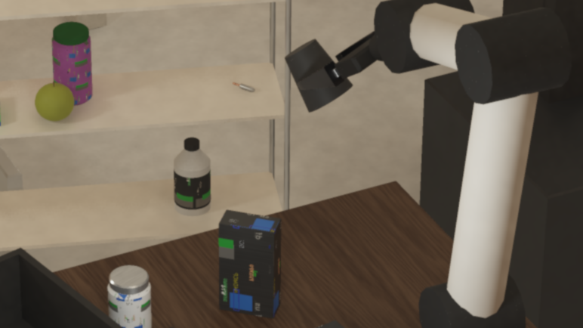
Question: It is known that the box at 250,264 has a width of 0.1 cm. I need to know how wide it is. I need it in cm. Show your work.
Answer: 0.1 cm can't be right, so I'll go by the picture.
Depth ≈ 409.4 cm
Endpoints: (219, 264), (280, 264)
Span in pixels = 280 − 219 = 61 px
Focal length ≈ 2750 px
Physical span = depth × span in pixels ÷ focal length = 409.4 × 61 ÷ 2750 = 9.1 cm
